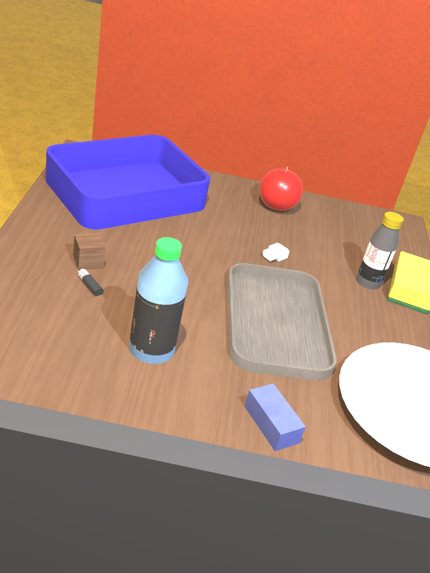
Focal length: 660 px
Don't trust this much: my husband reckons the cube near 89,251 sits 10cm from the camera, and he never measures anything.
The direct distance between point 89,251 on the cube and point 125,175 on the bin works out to 30.5cm.
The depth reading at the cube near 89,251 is 96.3cm.
